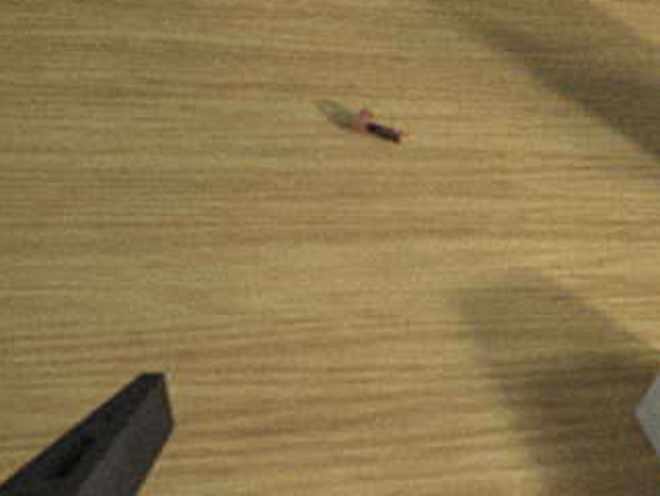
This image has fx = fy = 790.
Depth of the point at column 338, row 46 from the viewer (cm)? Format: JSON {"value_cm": 39.1}
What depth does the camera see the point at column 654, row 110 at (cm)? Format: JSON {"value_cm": 36.2}
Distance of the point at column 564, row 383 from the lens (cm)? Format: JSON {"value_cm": 28.1}
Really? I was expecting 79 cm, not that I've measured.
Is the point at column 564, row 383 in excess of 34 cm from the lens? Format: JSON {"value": false}
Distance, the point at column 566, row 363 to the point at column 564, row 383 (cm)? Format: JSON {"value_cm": 0.8}
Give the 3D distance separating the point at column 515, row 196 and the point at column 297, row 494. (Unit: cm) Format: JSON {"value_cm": 14.8}
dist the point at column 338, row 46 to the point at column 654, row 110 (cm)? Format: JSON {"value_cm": 16}
